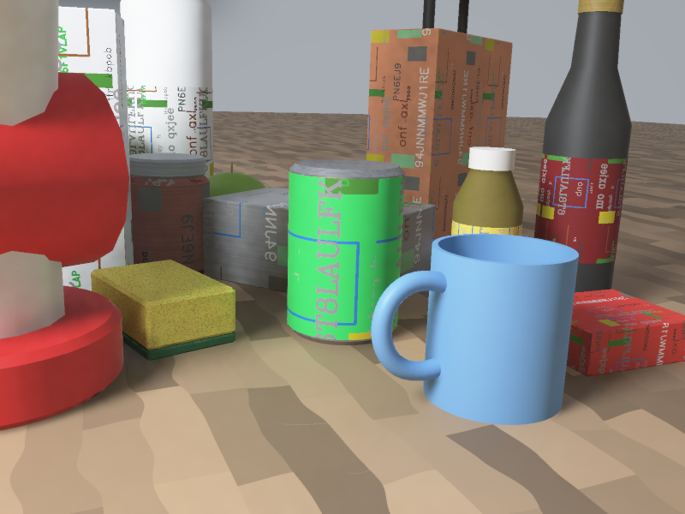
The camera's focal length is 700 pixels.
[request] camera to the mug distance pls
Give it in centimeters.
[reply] 32.8cm
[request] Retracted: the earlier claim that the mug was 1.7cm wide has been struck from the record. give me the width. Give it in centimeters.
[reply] 9.8cm
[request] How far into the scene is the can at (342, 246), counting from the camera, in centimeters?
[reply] 41.7cm
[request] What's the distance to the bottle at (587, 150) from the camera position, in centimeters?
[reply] 48.4cm
